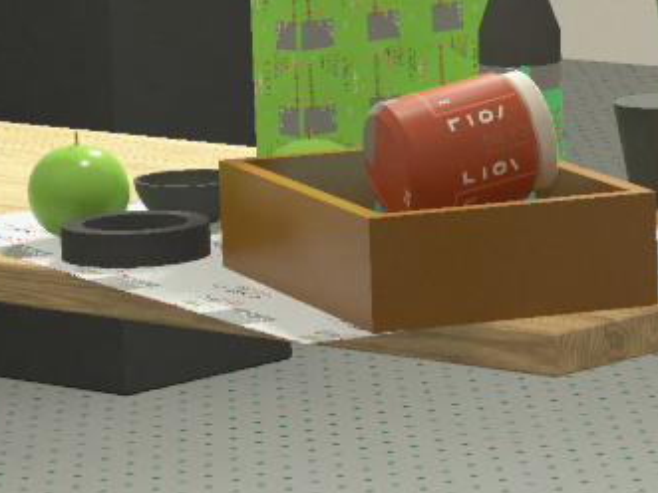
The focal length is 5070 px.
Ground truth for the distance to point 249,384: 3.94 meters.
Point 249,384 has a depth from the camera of 3.94 meters.
